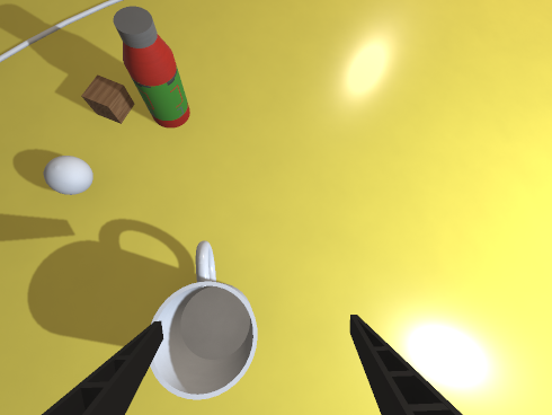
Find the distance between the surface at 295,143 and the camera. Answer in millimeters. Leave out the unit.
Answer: 336
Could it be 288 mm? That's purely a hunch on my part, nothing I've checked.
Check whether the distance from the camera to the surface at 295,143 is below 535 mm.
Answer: Yep
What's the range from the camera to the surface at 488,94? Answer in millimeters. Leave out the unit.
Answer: 401
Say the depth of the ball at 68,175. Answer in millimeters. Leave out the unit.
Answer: 255
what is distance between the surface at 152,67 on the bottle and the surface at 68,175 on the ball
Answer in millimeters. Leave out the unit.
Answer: 132
